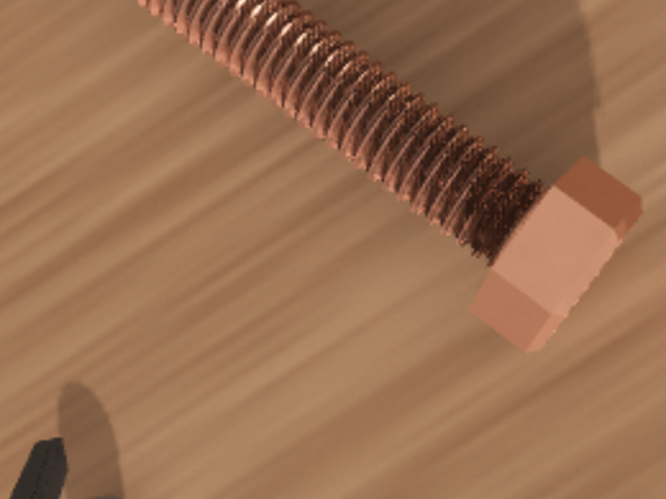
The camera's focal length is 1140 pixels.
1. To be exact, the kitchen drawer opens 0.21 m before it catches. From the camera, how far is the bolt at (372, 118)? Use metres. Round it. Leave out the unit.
0.17
